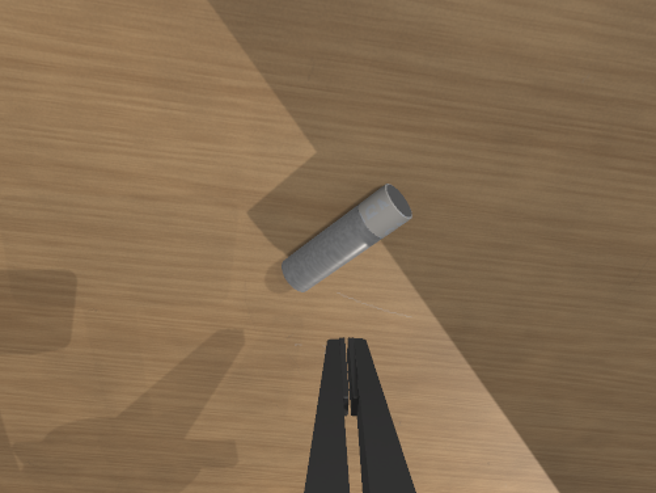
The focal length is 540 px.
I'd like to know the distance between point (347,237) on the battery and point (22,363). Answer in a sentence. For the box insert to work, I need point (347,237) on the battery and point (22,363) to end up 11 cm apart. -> They're about 17.2 cm apart.
